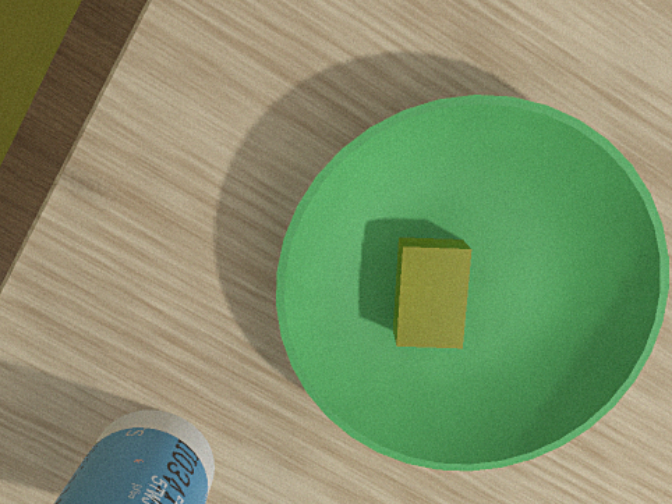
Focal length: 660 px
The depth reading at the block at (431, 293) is 24 cm.
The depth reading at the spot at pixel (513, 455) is 25 cm.
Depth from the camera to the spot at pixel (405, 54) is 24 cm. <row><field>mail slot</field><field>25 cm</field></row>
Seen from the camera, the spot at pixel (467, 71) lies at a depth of 24 cm.
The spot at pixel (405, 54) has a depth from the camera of 24 cm.
